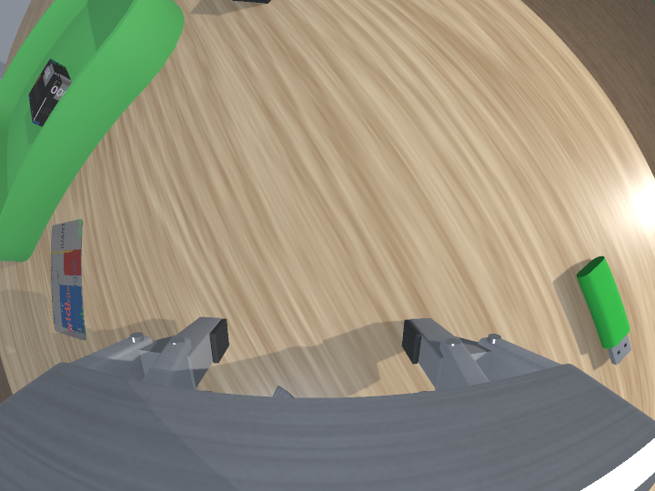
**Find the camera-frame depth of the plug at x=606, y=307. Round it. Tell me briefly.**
It's roughly 9 centimetres from the lens.

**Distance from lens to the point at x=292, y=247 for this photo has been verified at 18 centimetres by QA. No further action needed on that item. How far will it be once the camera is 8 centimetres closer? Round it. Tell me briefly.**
That comes to 10 centimetres.

